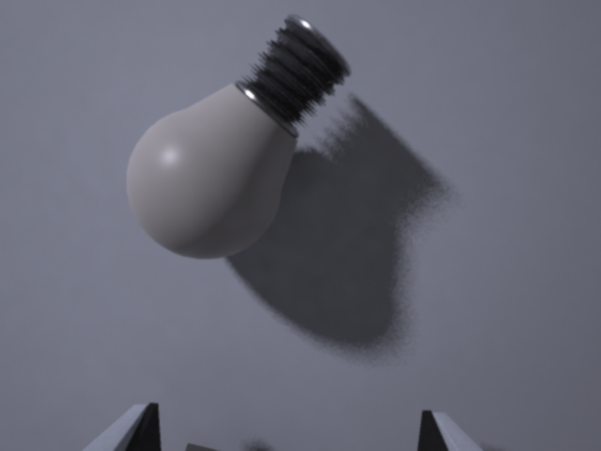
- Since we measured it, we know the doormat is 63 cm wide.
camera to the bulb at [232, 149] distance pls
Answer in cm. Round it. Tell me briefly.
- Depth: 7 cm.
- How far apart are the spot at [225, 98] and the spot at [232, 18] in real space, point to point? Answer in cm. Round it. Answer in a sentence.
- That's roughly 3 cm.
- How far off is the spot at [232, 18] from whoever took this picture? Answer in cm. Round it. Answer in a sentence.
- That's 9 cm.
